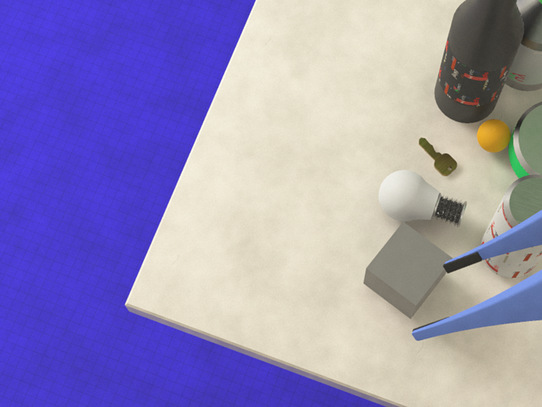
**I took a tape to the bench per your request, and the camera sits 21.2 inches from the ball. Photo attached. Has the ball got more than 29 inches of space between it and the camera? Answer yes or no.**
no

